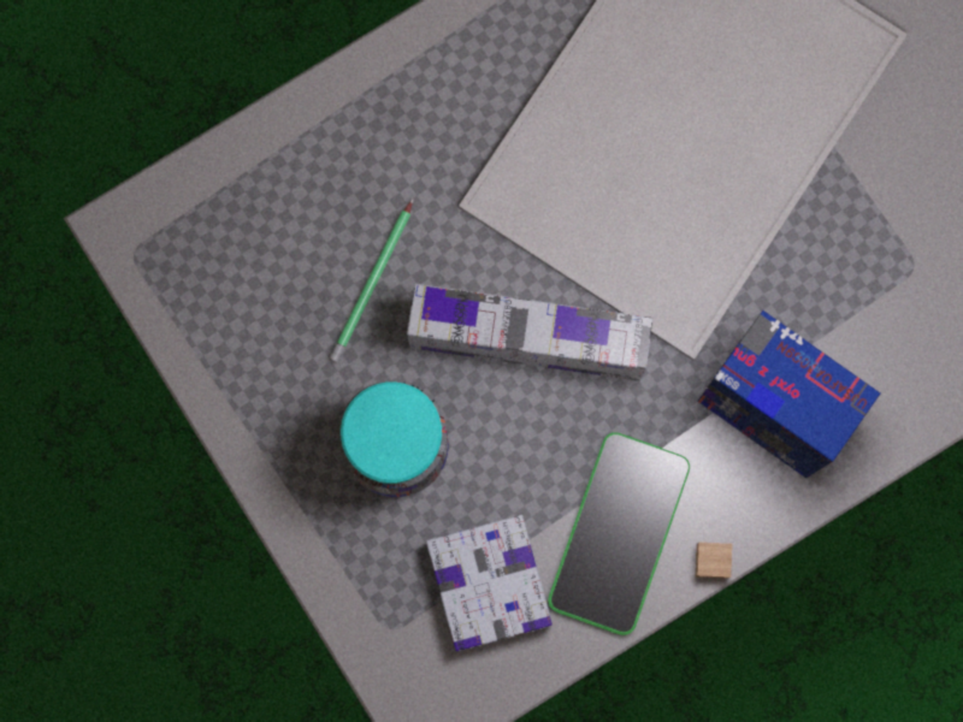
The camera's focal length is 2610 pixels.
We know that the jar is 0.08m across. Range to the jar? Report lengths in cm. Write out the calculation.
Actual size = 8.0 cm, as given
Endpoints: (340, 449), (446, 428)
Apparent size = √((446 − 340)² + (449 − 428)²) = 108 px
Depth = focal length × actual size ÷ apparent size = 2610 × 8.0 ÷ 108 = 193.3 cm
